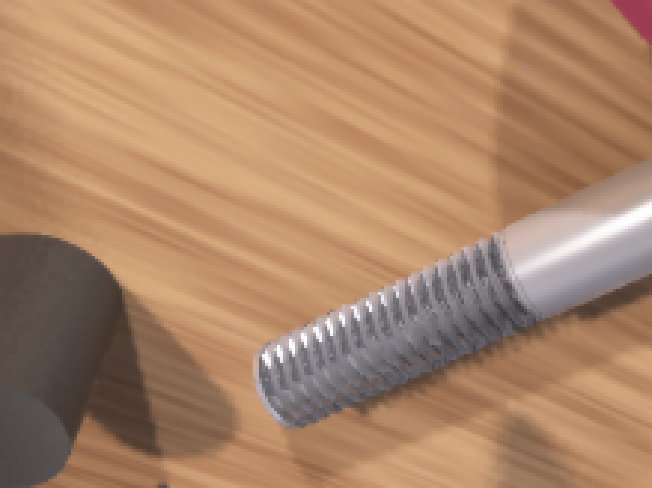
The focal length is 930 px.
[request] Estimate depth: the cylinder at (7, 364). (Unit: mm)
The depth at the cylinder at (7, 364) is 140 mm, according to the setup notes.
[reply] 140
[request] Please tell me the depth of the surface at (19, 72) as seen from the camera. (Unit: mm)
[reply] 142
